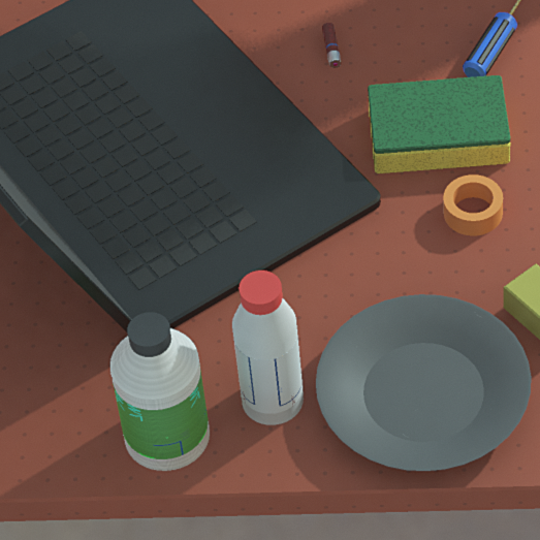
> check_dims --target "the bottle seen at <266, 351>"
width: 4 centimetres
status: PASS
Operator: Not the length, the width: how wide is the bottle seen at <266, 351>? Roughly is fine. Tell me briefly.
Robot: 4 centimetres, going by the figure you gave.
